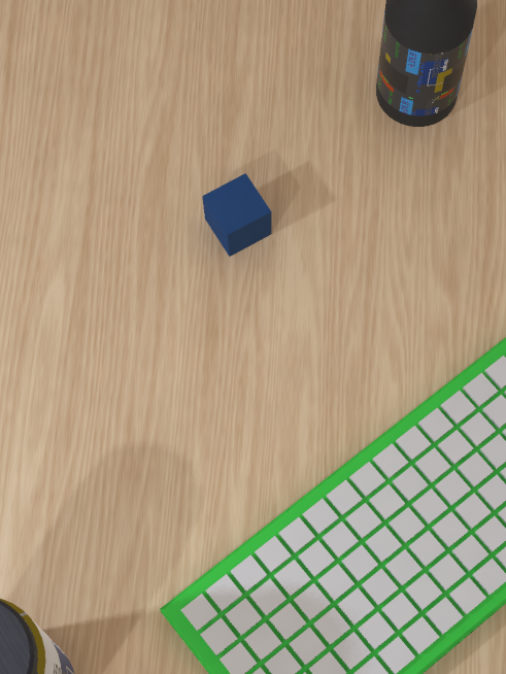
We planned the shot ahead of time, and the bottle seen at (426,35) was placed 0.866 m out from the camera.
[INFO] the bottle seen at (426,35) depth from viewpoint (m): 0.866
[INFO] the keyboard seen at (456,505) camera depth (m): 0.849
